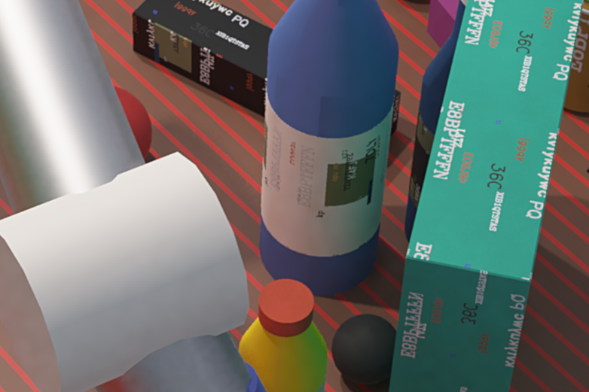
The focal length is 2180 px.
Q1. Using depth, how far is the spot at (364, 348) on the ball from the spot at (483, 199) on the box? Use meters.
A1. 0.252

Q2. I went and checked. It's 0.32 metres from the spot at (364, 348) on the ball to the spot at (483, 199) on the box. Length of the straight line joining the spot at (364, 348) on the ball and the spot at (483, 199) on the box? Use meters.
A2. 0.32

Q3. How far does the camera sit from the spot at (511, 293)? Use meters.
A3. 1.349

